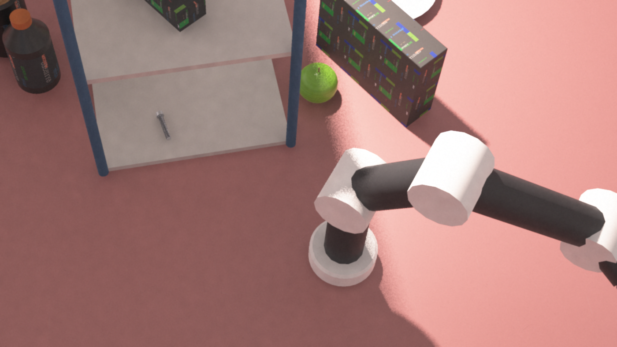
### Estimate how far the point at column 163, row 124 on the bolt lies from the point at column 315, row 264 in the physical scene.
0.33 m.

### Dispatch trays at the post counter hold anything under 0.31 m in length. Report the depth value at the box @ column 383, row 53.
1.48 m.

